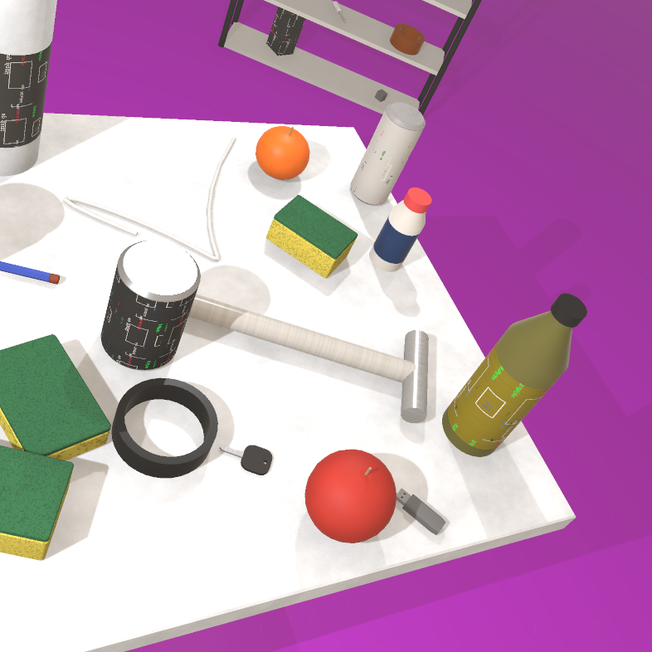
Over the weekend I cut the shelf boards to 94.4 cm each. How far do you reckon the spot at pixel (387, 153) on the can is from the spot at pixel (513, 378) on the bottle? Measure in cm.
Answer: Estimated: 37.1 cm.
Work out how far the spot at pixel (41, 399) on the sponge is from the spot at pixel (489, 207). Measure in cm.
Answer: It comes to 228.7 cm.
